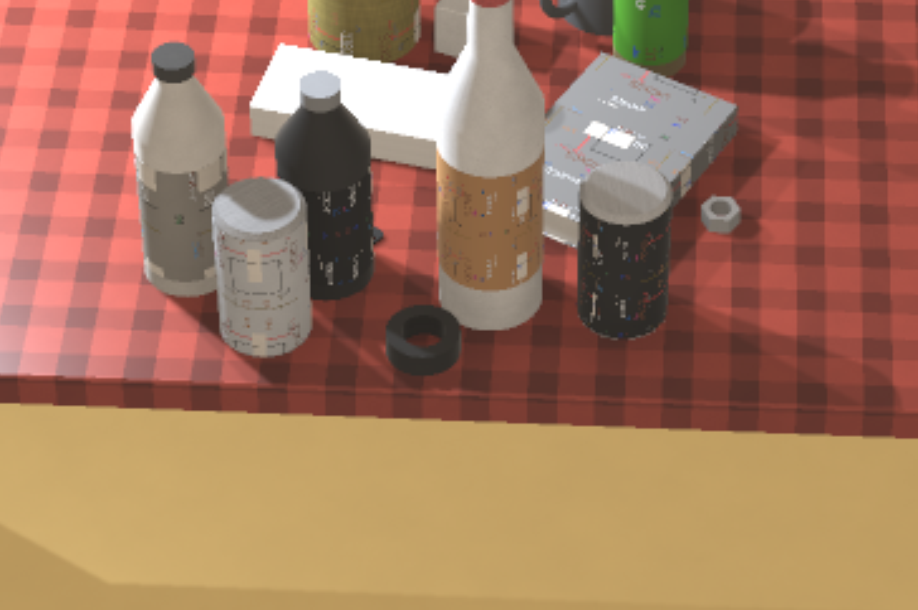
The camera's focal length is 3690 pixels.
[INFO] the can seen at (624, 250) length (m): 0.13
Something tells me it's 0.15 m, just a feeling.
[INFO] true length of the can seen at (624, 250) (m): 0.13
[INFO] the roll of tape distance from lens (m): 2.63
